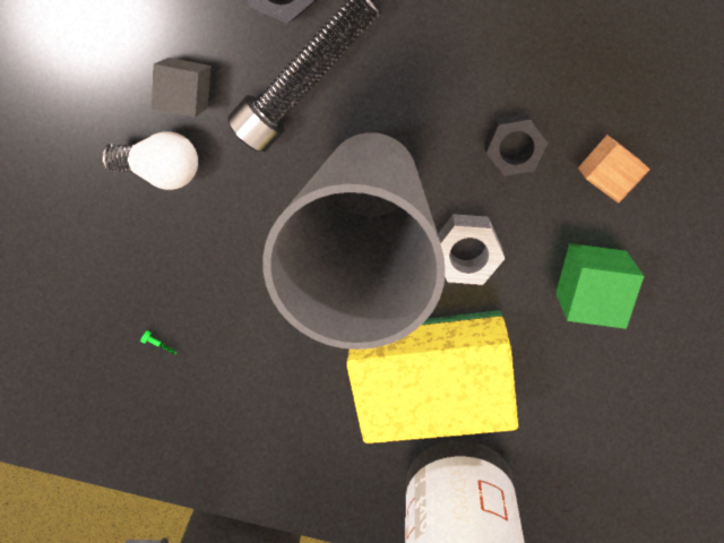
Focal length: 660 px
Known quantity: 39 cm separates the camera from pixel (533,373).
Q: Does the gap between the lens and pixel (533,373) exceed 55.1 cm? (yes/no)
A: No
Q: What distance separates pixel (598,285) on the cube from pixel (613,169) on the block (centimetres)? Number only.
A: 5.8
